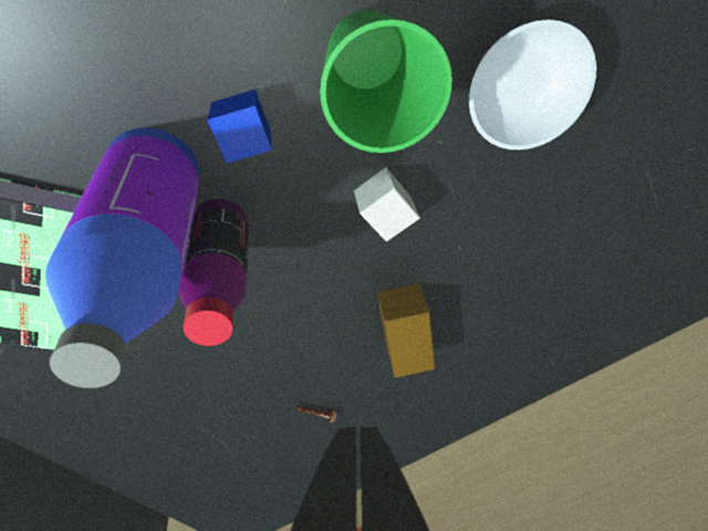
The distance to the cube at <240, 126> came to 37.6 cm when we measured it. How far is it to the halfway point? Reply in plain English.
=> That comes to 18.8 cm.
